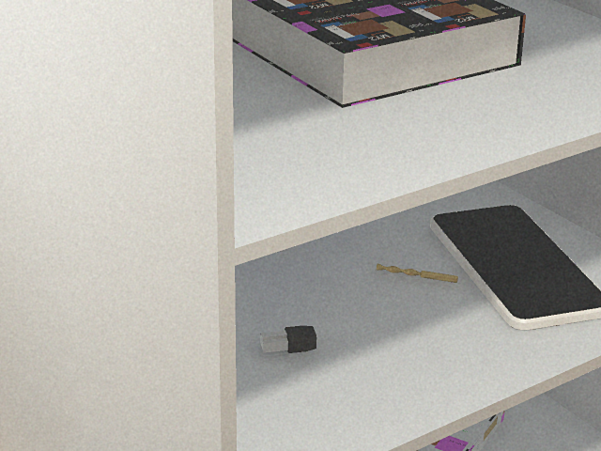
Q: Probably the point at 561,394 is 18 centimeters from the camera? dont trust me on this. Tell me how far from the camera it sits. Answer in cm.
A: 98.5 centimeters
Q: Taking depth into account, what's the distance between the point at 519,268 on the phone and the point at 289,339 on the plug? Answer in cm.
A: 17.6 centimeters
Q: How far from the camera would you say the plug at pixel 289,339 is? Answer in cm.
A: 76.7 centimeters
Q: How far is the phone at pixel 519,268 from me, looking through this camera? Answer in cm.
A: 84.9 centimeters
